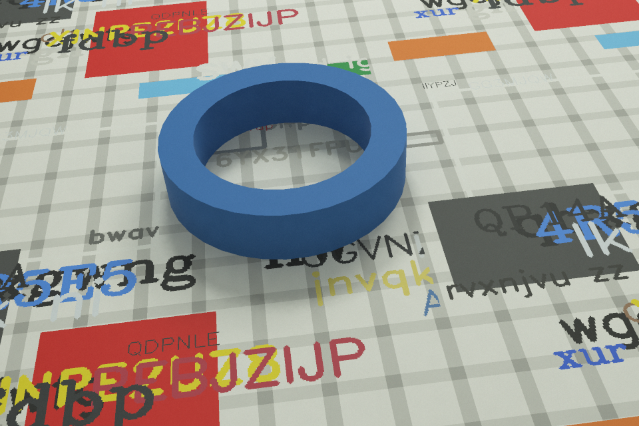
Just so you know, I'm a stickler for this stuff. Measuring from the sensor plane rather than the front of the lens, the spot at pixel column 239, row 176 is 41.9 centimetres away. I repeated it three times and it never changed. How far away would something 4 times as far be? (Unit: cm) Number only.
167.6

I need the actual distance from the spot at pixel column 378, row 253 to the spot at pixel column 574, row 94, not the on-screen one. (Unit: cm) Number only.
16.8

